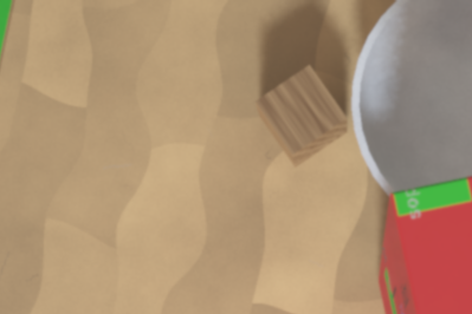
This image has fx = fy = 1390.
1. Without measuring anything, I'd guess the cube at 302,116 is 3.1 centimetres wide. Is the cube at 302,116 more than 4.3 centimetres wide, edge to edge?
no
